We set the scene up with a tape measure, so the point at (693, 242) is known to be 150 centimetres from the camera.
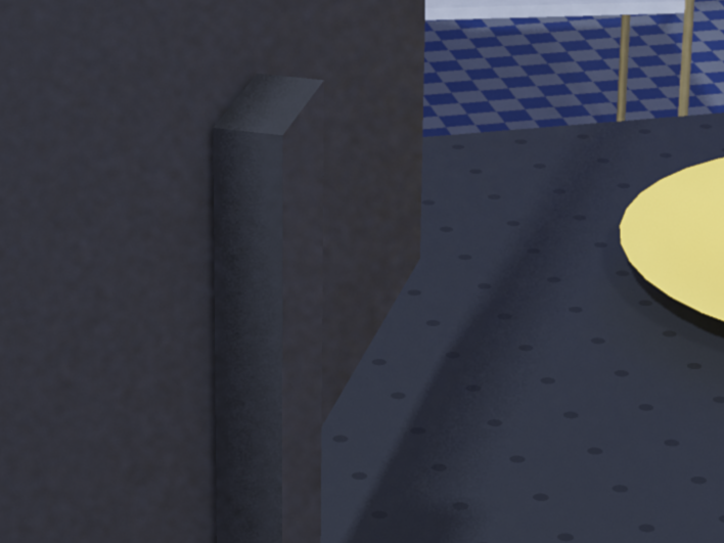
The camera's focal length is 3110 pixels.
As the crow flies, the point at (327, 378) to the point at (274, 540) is 15.1 centimetres.
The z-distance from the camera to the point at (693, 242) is 150 centimetres.
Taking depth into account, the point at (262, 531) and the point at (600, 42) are 255.7 centimetres apart.
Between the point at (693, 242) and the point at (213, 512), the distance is 52.4 centimetres.
